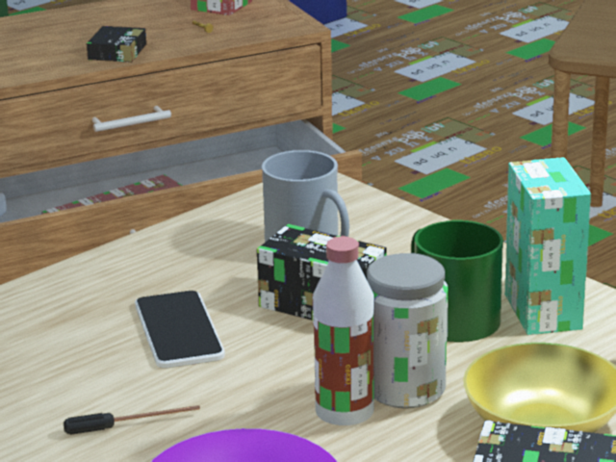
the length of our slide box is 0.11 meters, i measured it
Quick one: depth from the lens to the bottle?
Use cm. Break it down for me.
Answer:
True size ≈ 18.6 cm
Edges: (343, 237), (343, 424)
Size in pixels = 424 - 237 = 187 px
Focal length ≈ 1770 px
Distance = focal length × true size / size in pixels = 1770 × 18.6 / 187 = 176.1 cm
